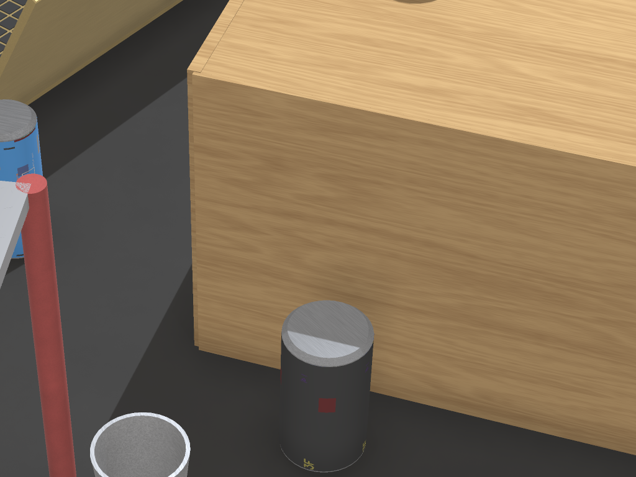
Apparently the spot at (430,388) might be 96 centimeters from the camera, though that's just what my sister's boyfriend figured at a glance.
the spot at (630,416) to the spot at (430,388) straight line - 15.3 centimeters
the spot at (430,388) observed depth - 130.9 centimeters
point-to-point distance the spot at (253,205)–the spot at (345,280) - 9 centimeters
